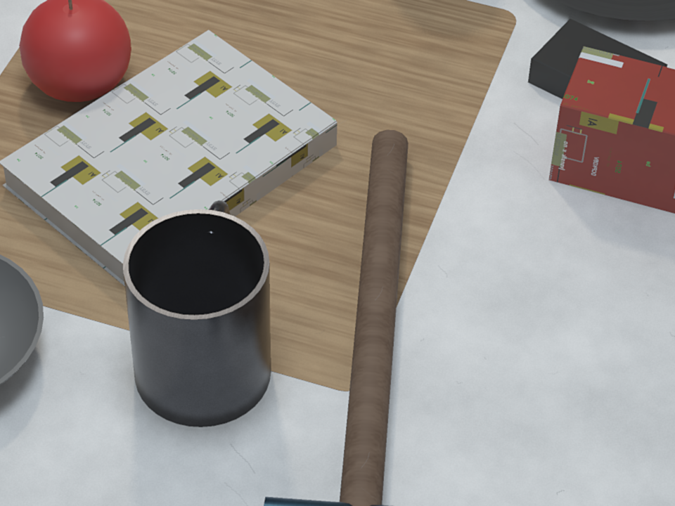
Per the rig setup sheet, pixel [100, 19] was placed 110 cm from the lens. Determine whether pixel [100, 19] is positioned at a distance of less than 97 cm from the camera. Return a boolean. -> false
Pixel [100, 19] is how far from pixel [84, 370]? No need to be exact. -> approximately 23 cm
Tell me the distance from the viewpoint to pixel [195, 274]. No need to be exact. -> approximately 99 cm
